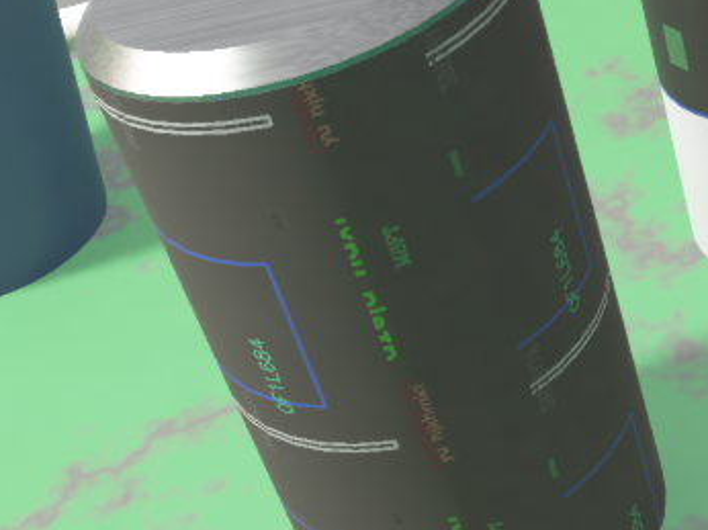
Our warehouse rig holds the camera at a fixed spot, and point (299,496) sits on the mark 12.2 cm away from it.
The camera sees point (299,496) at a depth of 12.2 cm.
